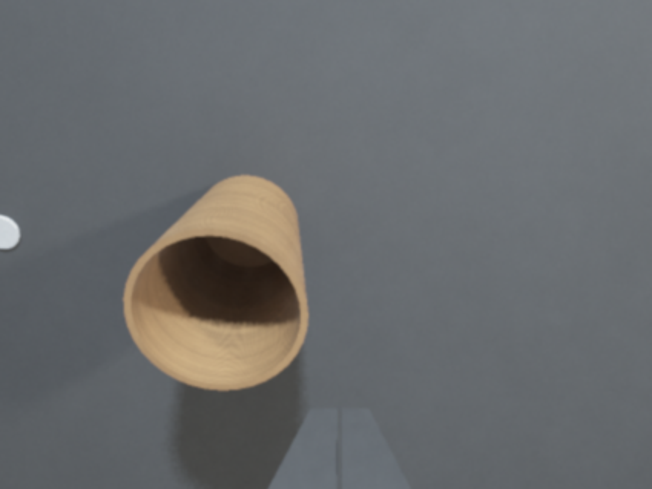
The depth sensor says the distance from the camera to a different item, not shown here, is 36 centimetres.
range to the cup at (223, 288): 39.2 centimetres.
